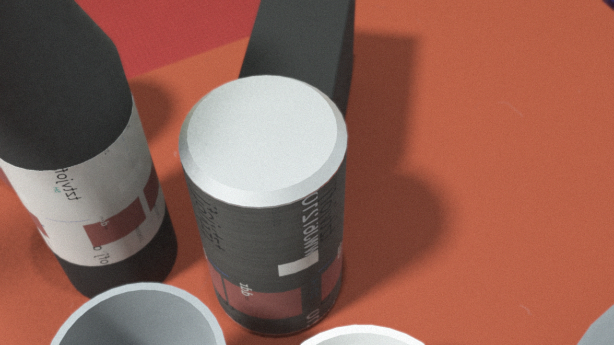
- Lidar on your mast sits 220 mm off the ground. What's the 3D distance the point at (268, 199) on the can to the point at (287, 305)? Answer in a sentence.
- Measured in 3D, the distance from the point at (268, 199) on the can to the point at (287, 305) is 85 mm.
